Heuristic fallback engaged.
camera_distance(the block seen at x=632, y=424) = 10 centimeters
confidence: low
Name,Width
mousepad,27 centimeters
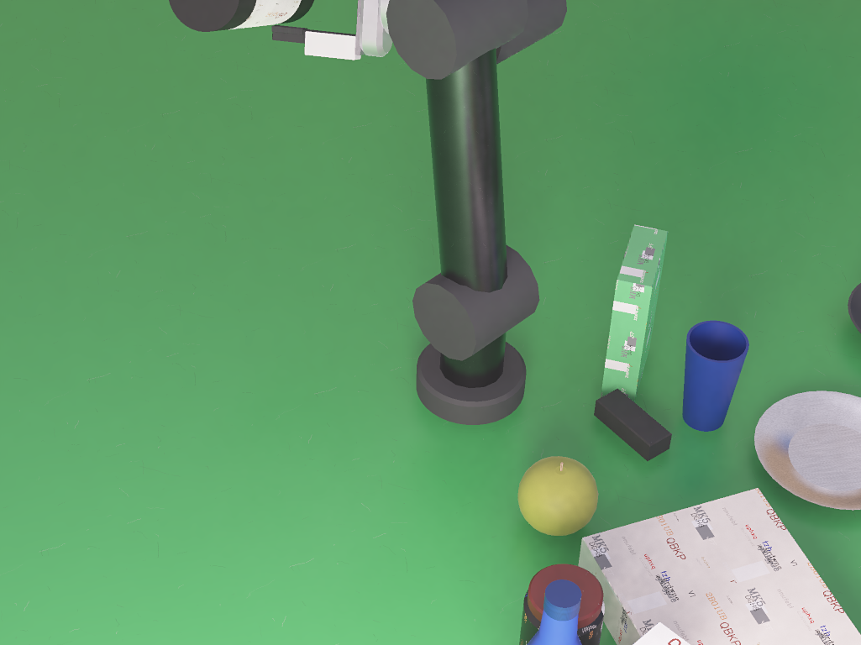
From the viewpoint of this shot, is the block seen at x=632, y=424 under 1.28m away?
No

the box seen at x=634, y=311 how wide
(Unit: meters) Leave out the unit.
0.04

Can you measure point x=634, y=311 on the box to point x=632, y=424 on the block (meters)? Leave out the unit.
0.12

